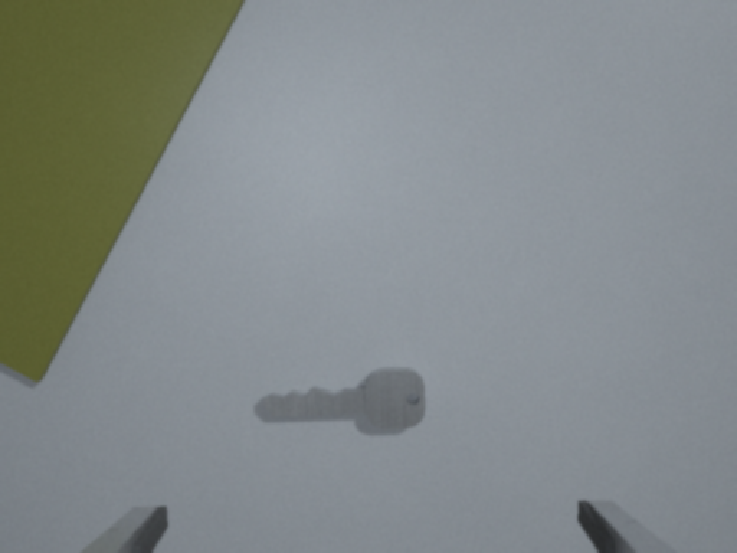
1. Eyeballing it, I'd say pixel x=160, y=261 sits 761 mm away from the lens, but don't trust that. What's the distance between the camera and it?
169 mm
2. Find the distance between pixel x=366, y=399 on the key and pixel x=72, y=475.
96 mm
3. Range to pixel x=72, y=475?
176 mm
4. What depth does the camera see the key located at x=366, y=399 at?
170 mm
